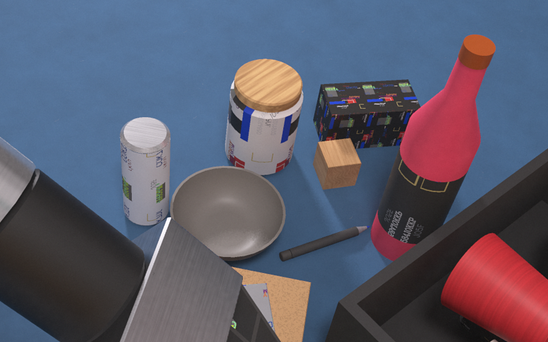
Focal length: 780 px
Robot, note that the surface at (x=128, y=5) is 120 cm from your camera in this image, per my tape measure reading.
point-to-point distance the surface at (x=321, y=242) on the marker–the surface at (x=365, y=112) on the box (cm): 18.7
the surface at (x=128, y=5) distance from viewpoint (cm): 120
